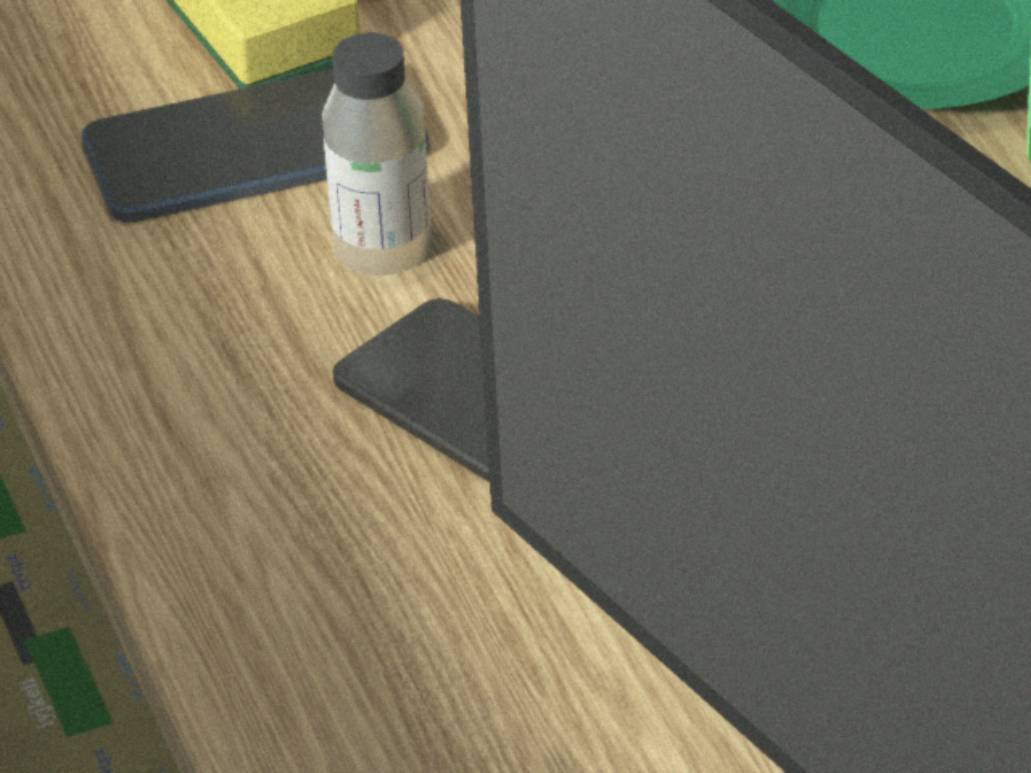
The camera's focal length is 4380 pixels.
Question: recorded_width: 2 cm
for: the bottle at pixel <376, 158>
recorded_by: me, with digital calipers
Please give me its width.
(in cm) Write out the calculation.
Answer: Actual span = 2.0 cm (from the question)
So the width is 2.0 cm.
